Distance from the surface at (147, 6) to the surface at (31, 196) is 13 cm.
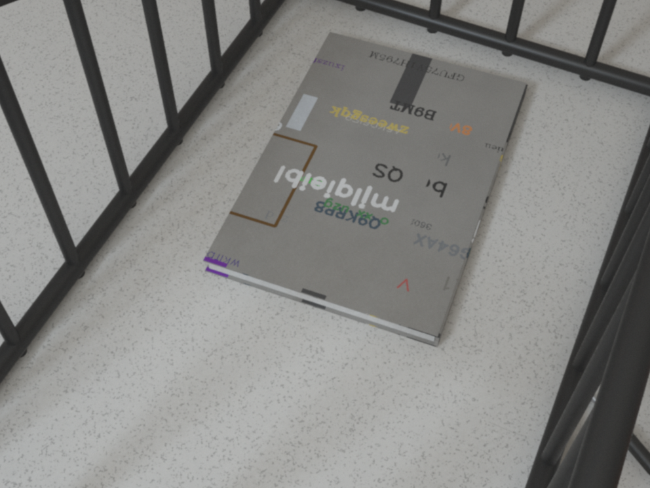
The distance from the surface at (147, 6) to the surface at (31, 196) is 13 cm.
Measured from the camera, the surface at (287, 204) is 47.2 cm away.
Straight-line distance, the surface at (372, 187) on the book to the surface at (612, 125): 15.2 cm.
